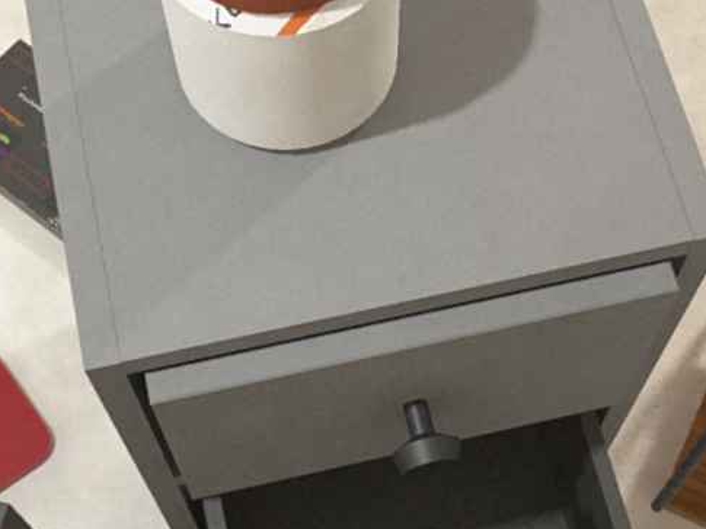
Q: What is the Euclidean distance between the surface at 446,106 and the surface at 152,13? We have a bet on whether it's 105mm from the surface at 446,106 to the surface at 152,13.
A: About 119mm
